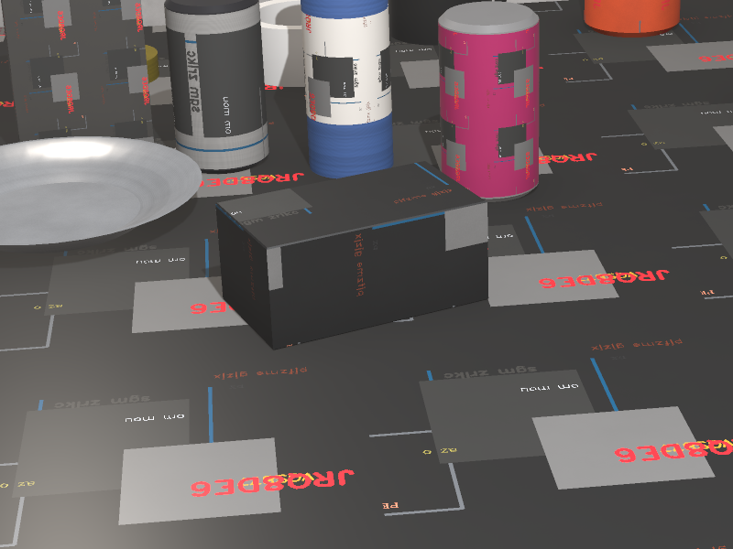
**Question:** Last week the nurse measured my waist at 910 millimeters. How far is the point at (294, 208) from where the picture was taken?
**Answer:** about 1022 millimeters

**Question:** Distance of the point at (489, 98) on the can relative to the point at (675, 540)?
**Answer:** about 426 millimeters

